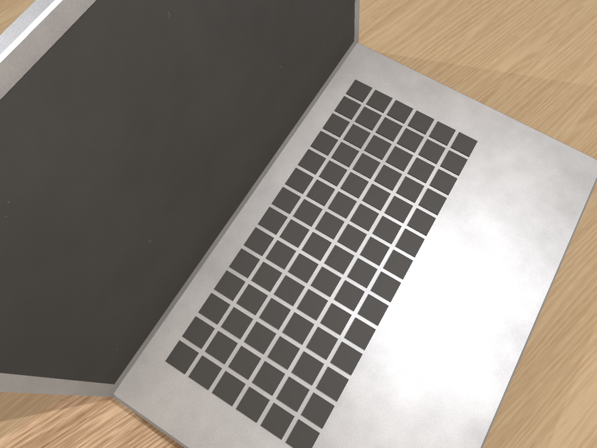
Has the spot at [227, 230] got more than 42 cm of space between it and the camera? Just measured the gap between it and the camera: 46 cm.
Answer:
Yes.
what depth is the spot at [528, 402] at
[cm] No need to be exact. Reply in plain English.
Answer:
Depth: 42 cm.
